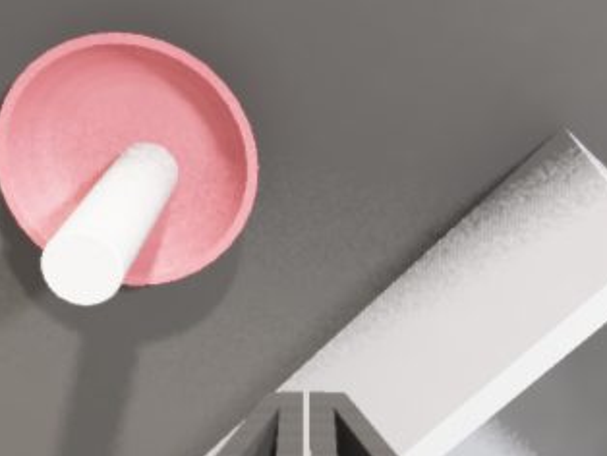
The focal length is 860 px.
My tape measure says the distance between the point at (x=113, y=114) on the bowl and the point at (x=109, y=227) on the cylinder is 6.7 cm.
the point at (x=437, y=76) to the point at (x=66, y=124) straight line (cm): 11.7
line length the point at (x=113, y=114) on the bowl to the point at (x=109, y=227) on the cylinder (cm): 6.7
